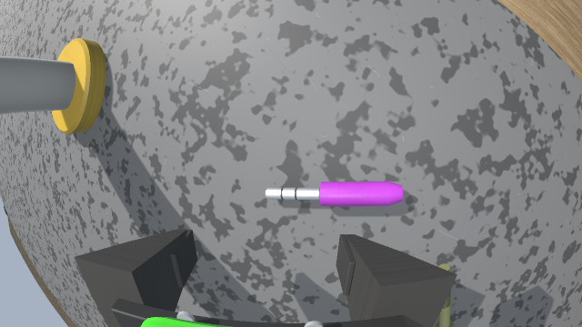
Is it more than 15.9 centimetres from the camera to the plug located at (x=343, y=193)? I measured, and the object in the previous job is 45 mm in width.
No.
